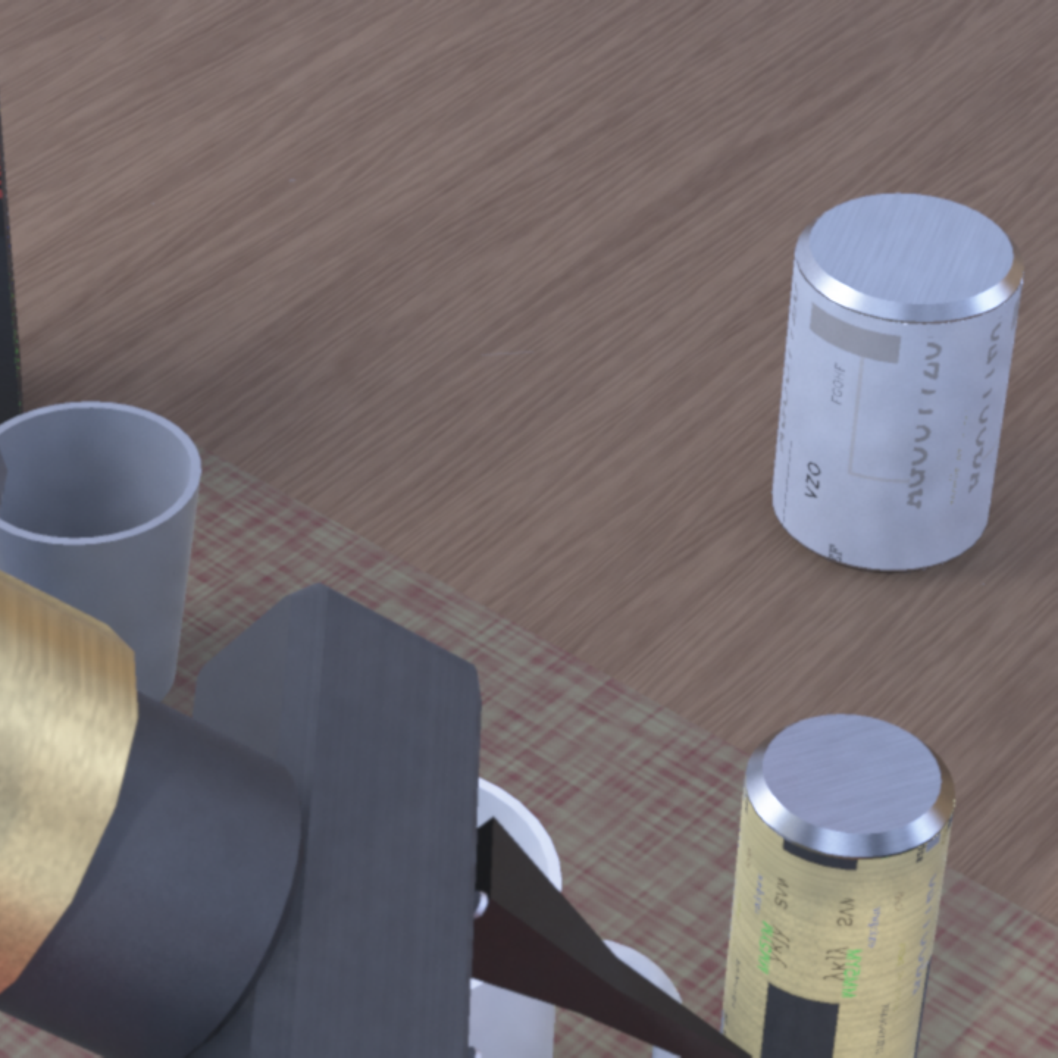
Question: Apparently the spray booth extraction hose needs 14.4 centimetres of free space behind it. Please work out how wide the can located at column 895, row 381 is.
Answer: approximately 7.2 centimetres

